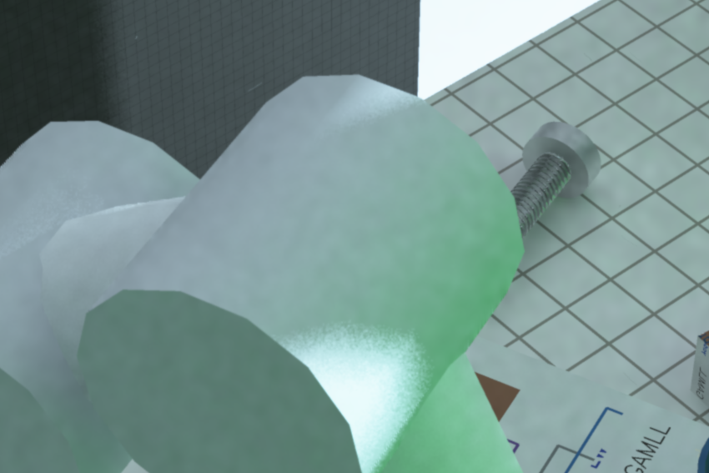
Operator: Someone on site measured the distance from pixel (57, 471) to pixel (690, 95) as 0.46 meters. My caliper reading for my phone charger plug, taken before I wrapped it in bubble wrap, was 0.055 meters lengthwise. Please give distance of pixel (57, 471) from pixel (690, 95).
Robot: 0.46 meters.
